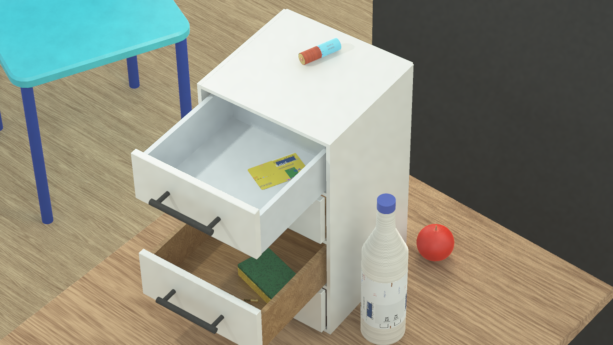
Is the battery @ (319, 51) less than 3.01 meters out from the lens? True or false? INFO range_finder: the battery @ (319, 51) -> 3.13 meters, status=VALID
False
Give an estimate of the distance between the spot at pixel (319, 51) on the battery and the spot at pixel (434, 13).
0.68 meters
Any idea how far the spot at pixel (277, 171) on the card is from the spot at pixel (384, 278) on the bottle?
0.28 meters
